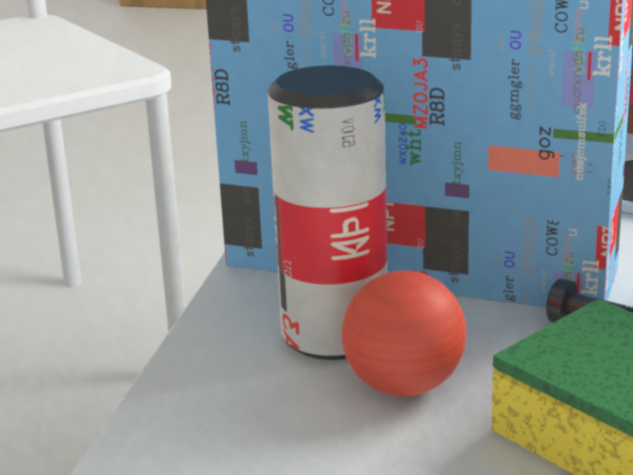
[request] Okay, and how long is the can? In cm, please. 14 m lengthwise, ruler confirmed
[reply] That 14 m doesn't fit this picture. I'd estimate 13.9 centimeters.
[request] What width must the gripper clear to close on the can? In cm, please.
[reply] 5.2 centimeters
